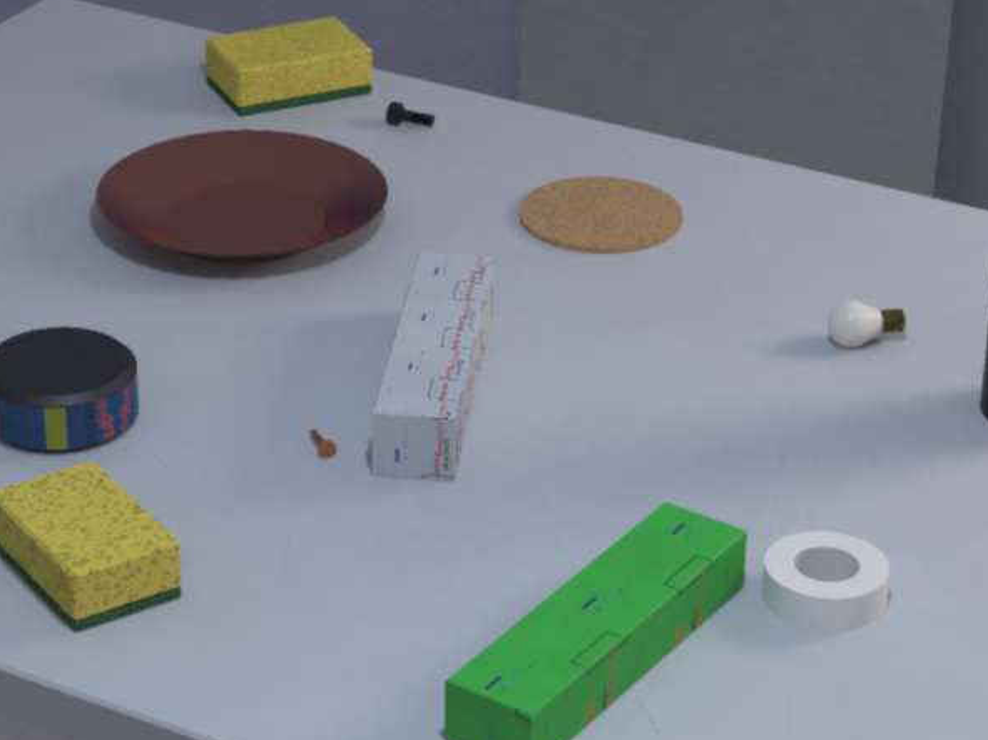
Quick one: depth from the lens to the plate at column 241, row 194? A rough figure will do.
The camera depth at the plate at column 241, row 194 is 186 centimetres.
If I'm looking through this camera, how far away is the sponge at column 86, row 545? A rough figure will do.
Relative to the camera, the sponge at column 86, row 545 sits at a depth of 145 centimetres.
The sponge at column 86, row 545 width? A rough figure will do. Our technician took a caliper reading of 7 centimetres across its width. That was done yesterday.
The width of the sponge at column 86, row 545 is 7 centimetres.
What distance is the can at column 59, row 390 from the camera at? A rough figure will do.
The distance from the camera to the can at column 59, row 390 is 166 centimetres.
